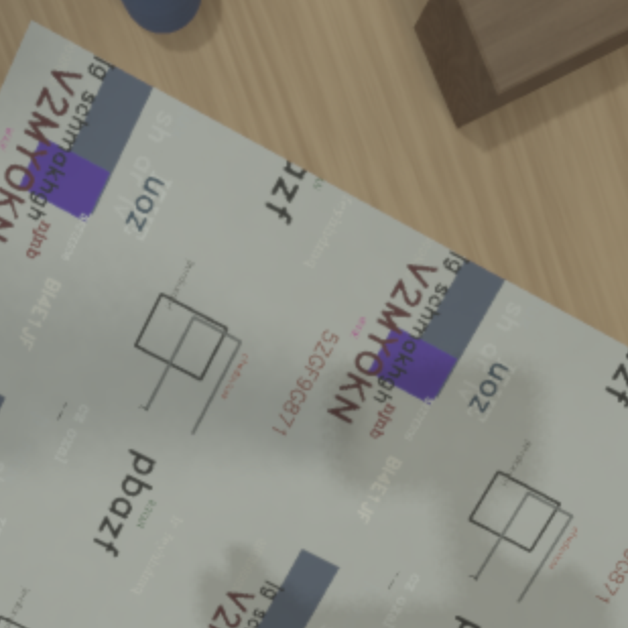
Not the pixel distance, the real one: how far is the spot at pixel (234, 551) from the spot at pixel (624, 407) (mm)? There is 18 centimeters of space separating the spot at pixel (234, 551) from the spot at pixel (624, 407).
180mm
